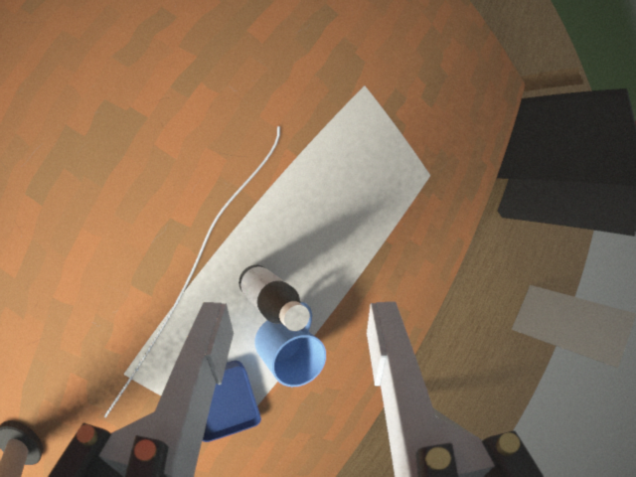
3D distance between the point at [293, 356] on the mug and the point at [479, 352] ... 96.1 inches
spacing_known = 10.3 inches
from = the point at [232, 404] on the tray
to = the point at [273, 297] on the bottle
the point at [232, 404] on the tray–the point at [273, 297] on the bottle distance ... 10.3 inches
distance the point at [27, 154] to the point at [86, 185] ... 4.1 inches
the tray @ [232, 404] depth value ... 19.2 inches
